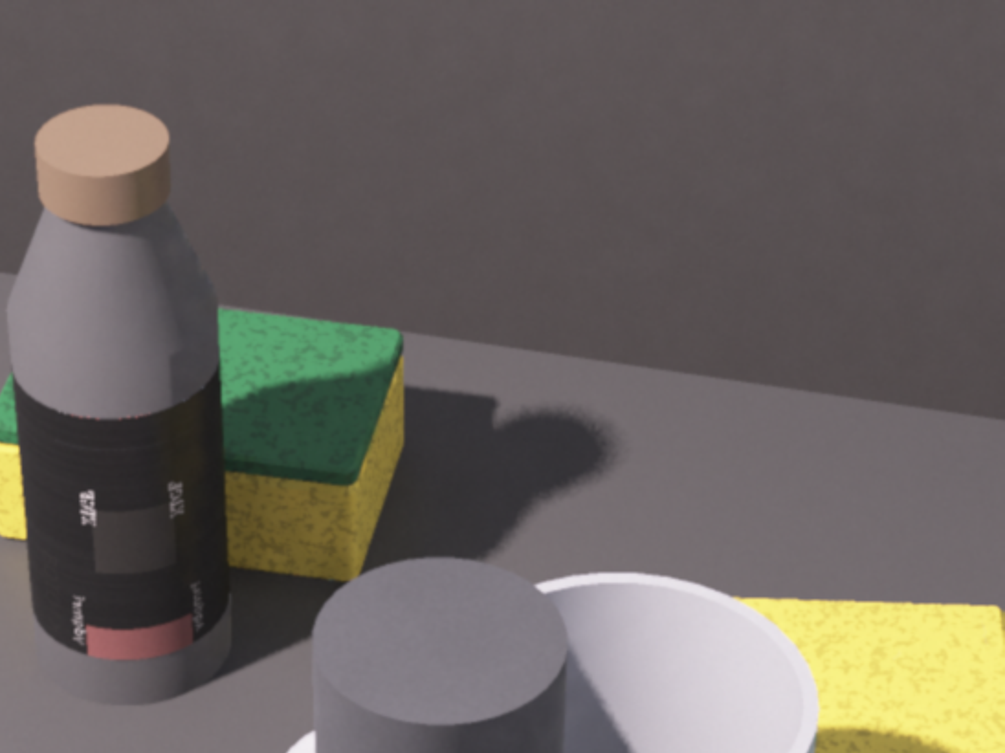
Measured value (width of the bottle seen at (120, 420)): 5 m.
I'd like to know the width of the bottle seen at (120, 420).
I think there's been a mix-up: it looks like 5 cm, not 5 m.
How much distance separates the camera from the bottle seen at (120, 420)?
79 cm.
